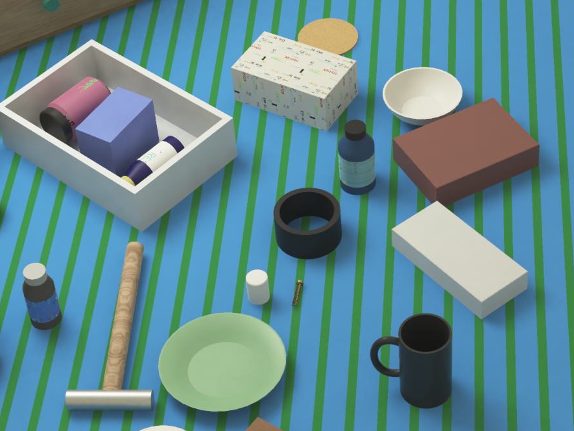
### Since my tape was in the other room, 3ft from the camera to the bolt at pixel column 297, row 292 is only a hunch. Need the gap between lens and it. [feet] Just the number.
7.3

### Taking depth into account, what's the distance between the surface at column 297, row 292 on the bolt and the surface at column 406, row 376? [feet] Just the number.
0.8

